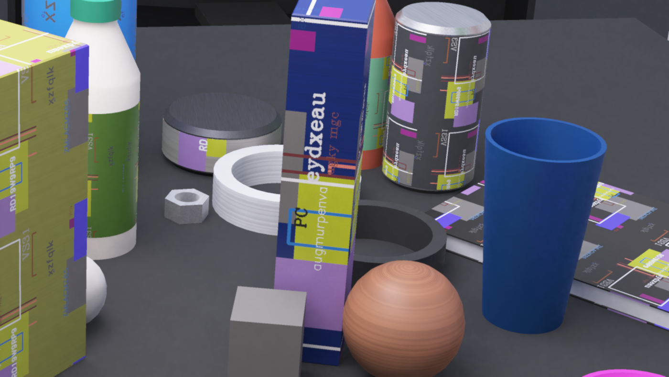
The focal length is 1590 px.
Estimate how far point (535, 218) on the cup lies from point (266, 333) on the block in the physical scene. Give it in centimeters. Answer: They're about 17.6 centimetres apart.
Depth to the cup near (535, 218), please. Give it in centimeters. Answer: Approximately 89.6 centimetres.
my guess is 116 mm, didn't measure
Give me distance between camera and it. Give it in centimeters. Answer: 89.6 centimetres or so.
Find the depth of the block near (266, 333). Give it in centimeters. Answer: 82.2 centimetres or so.
